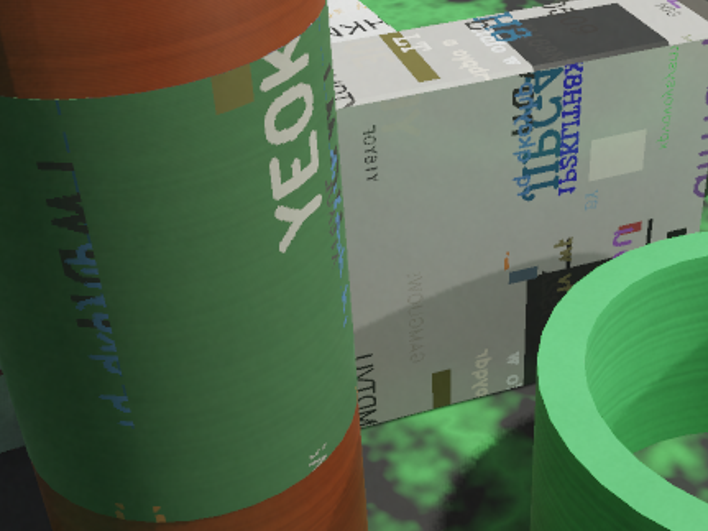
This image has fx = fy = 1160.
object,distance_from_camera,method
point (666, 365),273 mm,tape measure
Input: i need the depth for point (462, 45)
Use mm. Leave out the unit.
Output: 268
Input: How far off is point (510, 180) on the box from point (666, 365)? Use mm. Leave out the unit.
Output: 58
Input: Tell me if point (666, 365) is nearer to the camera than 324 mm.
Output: yes
